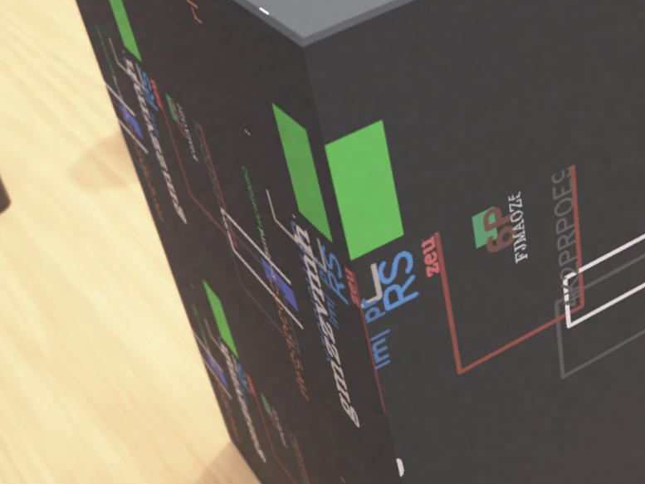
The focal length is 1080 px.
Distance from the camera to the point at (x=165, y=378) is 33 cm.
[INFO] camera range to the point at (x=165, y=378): 33 cm
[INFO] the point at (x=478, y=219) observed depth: 14.1 cm
